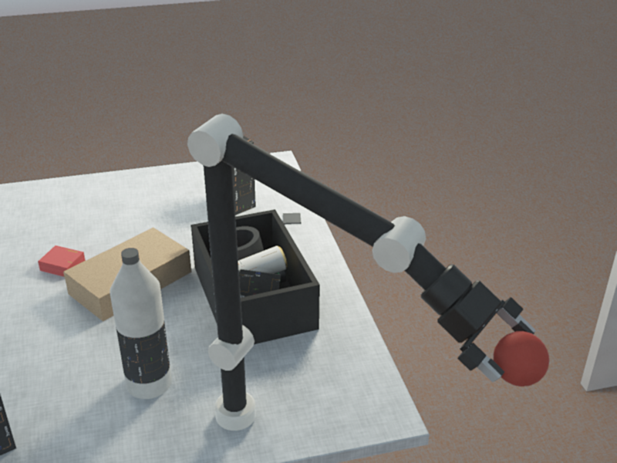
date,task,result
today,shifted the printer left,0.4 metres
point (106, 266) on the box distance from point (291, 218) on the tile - 0.5 metres
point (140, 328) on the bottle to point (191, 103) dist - 3.2 metres
